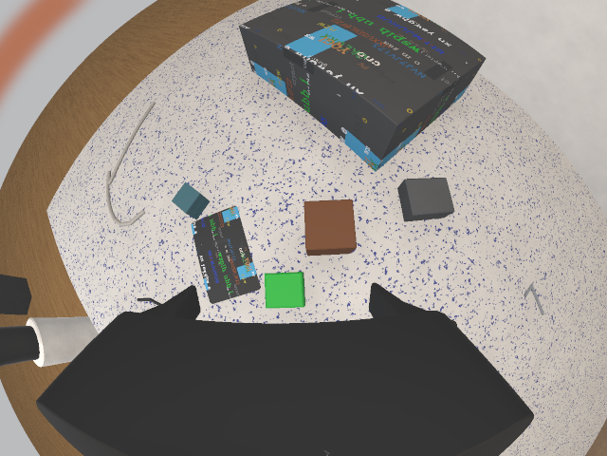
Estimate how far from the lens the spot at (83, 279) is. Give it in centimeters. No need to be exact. 22 centimetres
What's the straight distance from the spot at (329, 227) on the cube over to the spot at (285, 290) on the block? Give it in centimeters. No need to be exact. 6 centimetres
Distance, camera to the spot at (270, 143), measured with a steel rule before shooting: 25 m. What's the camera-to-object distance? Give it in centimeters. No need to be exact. I think there's been a mix-up: it looks like 25 centimetres, not 25 m.
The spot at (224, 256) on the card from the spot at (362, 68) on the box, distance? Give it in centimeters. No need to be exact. 21 centimetres
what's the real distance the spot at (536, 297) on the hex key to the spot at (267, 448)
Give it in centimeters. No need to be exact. 33 centimetres
